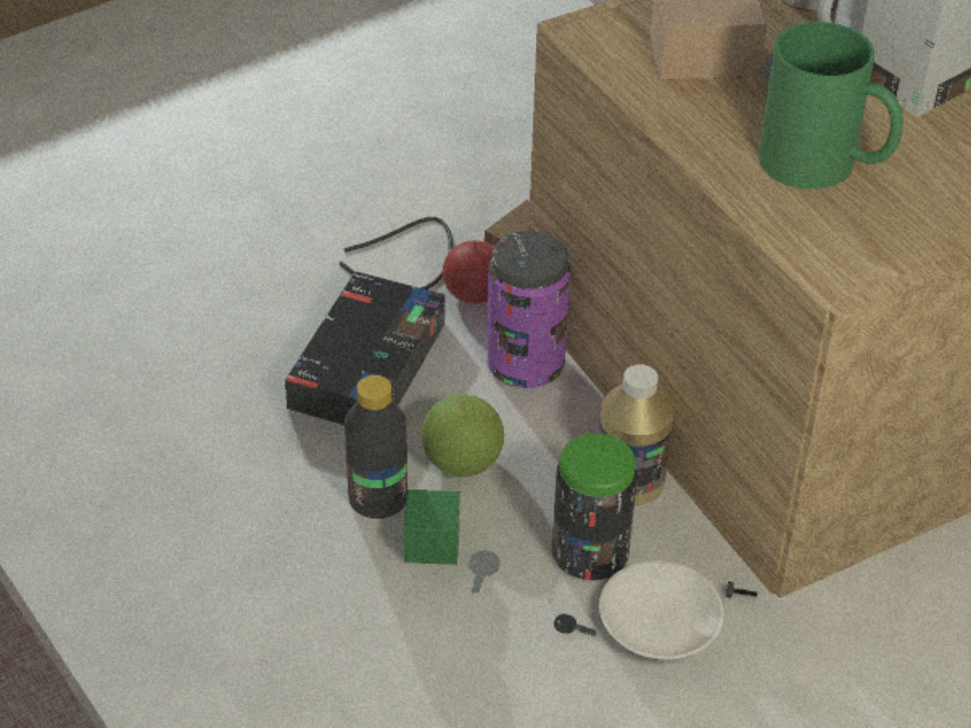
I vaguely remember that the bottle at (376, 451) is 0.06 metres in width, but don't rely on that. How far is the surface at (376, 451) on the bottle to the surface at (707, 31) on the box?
A straight line from the surface at (376, 451) on the bottle to the surface at (707, 31) on the box would be 0.46 metres long.
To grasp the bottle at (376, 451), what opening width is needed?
The bottle at (376, 451) measures 0.05 metres across.
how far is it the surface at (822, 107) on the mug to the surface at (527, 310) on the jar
The distance from the surface at (822, 107) on the mug to the surface at (527, 310) on the jar is 0.39 metres.
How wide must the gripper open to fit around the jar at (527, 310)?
The true width of the jar at (527, 310) is 0.07 metres.
